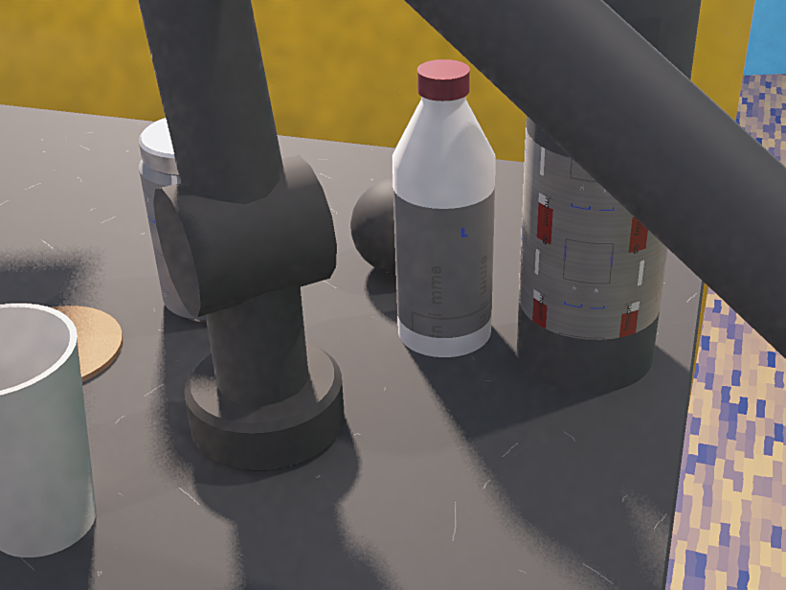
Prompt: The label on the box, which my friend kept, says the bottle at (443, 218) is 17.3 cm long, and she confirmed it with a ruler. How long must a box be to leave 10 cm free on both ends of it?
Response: 37.3 cm

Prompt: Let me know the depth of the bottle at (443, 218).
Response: Approx. 59.5 cm

